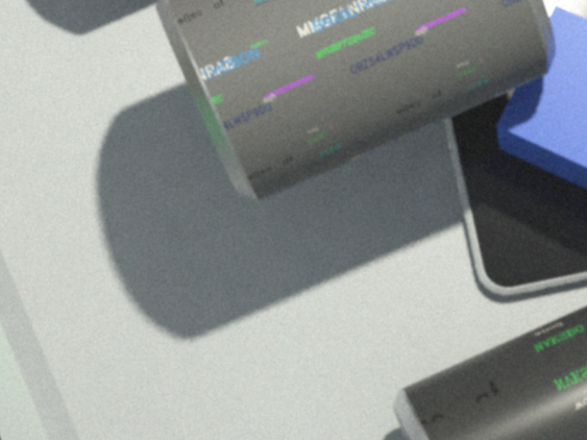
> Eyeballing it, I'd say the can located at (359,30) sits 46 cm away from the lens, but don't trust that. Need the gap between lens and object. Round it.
Approx. 58 cm.
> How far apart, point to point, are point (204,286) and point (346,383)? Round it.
Approx. 6 cm.
